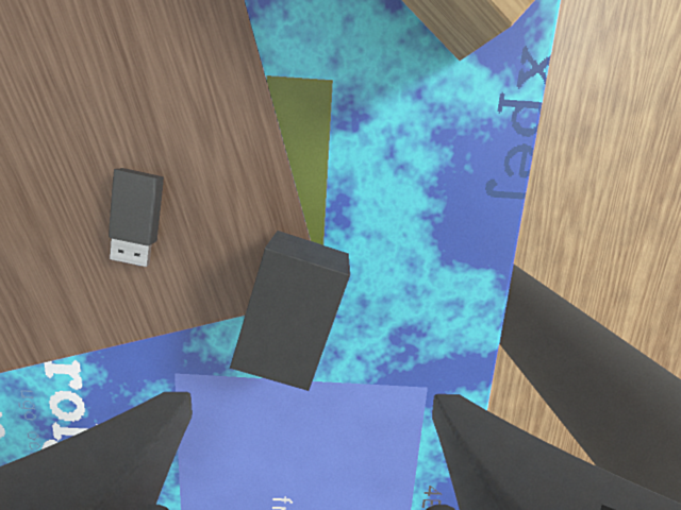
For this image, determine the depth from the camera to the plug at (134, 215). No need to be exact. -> 15 centimetres
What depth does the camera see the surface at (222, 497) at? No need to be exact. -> 20 centimetres
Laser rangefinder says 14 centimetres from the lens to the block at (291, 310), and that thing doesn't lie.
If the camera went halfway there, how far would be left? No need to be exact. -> 7 centimetres
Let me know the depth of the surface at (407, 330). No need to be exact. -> 18 centimetres
